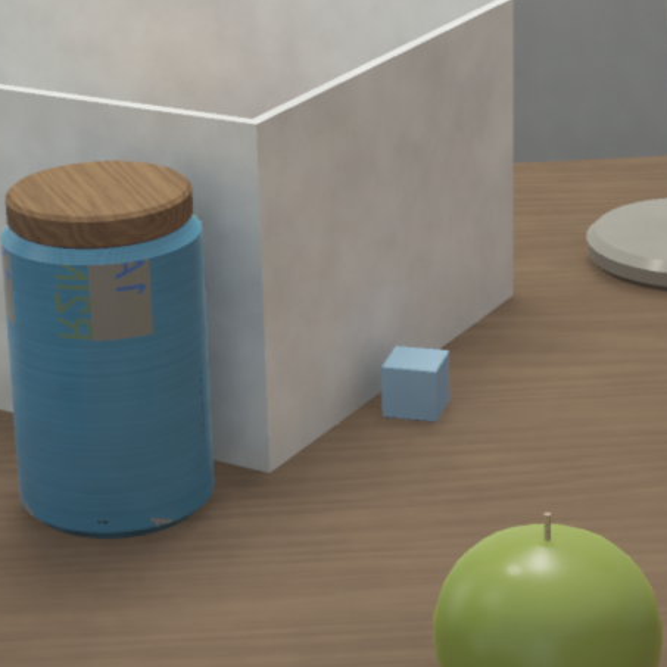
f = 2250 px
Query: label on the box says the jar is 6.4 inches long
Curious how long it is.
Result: 6.4 inches
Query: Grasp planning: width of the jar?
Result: approx. 3.4 inches
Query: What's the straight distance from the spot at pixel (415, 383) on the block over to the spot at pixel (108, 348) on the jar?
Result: approx. 7.7 inches
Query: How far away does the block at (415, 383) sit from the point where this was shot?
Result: approx. 42.3 inches
